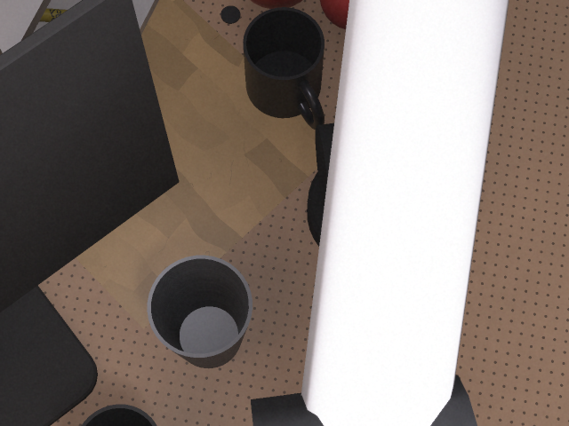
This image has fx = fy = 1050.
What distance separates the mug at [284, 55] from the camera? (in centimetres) 101.6
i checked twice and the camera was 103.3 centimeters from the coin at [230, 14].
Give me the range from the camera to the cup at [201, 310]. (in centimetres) 93.4
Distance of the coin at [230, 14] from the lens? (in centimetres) 103.3
